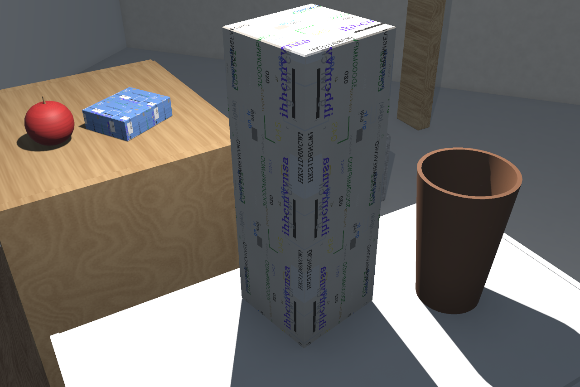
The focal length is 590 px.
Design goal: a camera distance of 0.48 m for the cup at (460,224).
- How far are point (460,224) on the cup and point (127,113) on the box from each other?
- 0.525 m
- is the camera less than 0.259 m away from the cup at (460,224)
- No
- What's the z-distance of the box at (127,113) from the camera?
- 0.772 m
